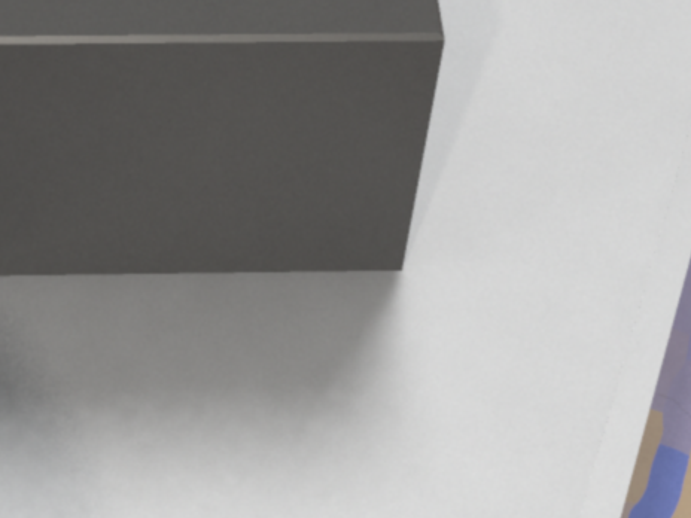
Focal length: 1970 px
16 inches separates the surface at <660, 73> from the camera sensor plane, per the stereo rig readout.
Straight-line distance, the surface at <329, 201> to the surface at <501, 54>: 3 inches.
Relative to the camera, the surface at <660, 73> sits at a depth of 16 inches.
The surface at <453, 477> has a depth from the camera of 13 inches.
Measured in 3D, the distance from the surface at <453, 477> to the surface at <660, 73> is 4 inches.
